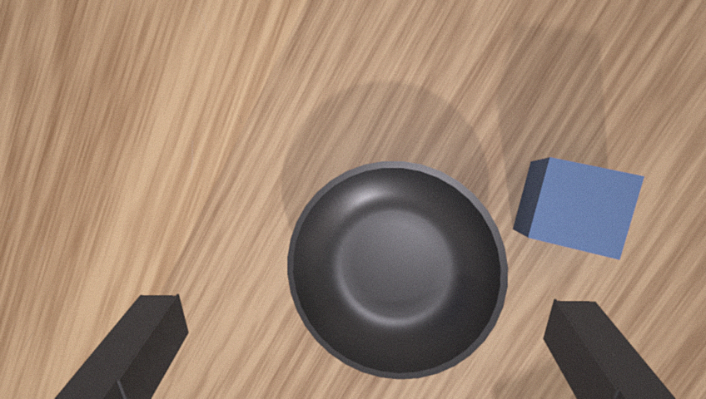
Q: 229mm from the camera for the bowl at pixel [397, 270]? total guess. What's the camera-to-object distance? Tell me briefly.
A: Relative to the camera, the bowl at pixel [397, 270] sits at a depth of 186mm.
